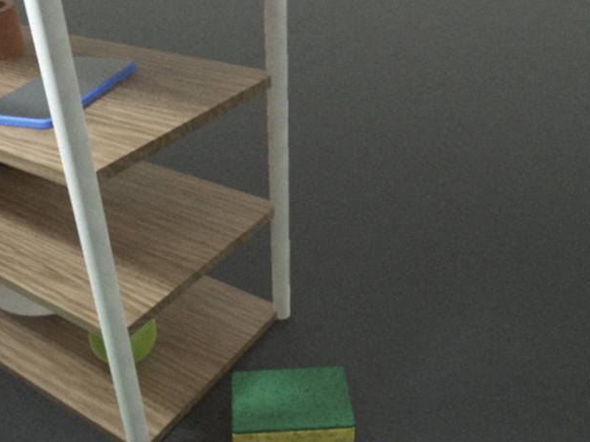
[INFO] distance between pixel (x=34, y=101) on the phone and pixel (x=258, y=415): 35 cm
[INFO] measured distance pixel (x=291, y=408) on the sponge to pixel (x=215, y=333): 15.2 cm
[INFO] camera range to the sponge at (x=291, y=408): 58.8 cm
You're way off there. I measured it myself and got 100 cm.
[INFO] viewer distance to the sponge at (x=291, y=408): 100 cm
